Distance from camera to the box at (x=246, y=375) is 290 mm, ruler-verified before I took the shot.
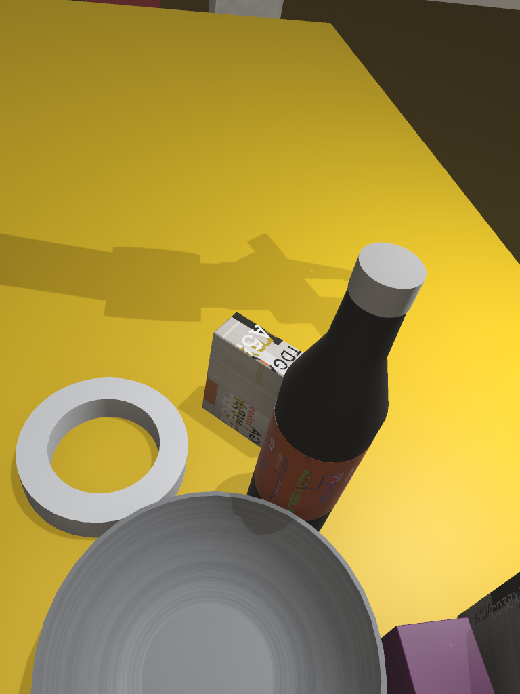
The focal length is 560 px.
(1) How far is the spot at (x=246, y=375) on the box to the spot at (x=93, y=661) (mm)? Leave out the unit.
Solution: 141
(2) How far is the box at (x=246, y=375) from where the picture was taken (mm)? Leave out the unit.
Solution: 290
